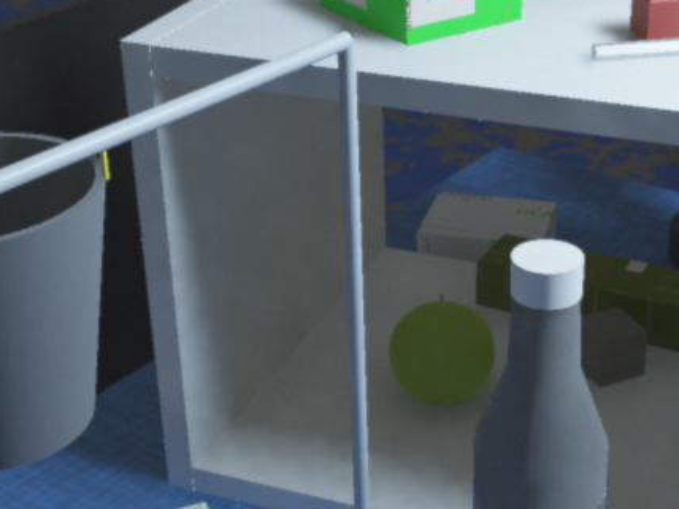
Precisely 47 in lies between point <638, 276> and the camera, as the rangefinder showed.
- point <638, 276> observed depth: 47 in
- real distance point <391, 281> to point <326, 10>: 15.8 in
